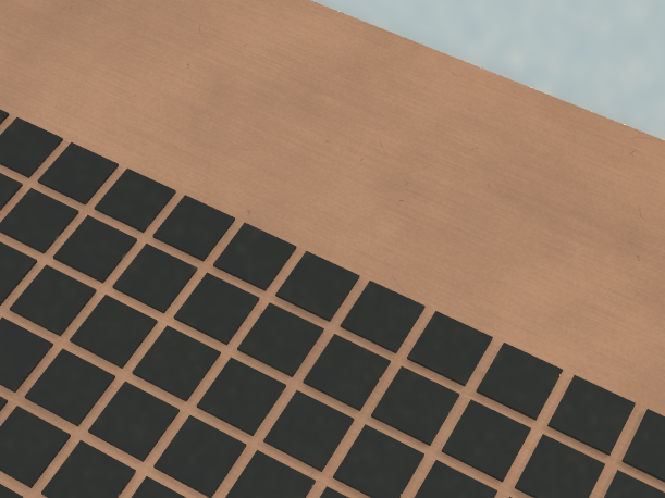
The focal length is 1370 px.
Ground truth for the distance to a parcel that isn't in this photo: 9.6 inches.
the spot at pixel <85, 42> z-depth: 16 inches
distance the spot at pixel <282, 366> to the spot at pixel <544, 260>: 3 inches
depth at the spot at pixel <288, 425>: 13 inches
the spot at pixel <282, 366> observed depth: 13.4 inches
